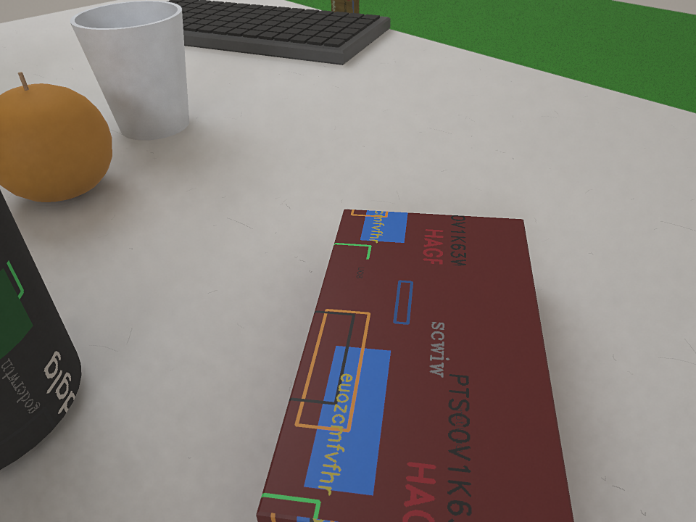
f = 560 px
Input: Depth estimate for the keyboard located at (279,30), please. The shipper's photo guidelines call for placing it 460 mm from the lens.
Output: 598 mm
